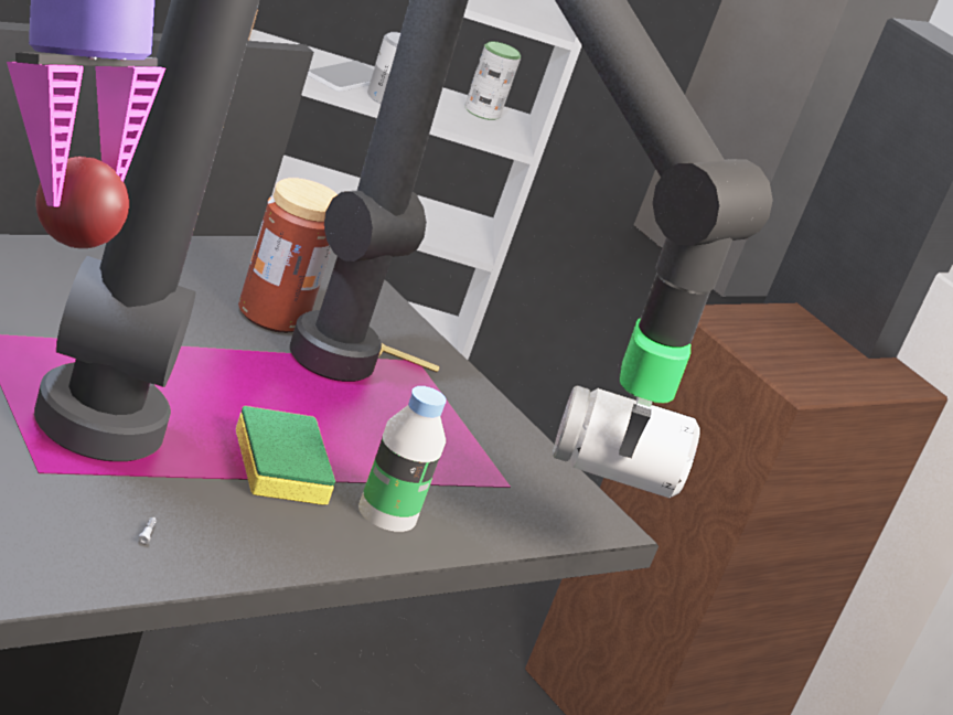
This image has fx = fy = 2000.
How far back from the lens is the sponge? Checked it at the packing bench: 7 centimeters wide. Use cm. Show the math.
True size = 7.0 cm (from the question)
Edges: (241, 449), (329, 462)
Size in the image = √((329 − 241)² + (462 − 449)²) = 89 px
Depth = focal length × true size ÷ size in the image = 2000 × 7.0 ÷ 89 = 157.3 cm
